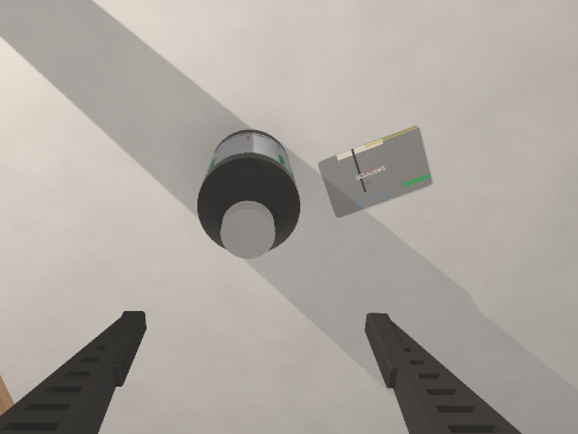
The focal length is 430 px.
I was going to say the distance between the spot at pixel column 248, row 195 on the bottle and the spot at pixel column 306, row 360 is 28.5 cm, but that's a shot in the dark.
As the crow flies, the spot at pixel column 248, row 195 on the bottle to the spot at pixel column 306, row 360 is 25 cm.
